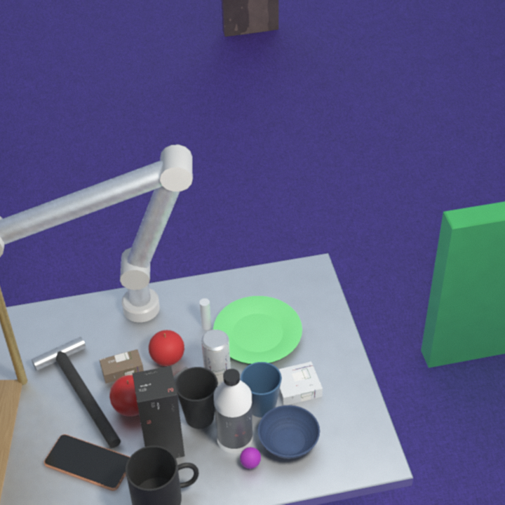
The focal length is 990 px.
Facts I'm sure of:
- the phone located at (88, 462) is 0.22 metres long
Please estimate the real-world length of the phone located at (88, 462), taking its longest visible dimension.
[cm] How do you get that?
Actual size ~ 22.0 cm, as given
No estimate is needed, so the answer is 22.0 cm.
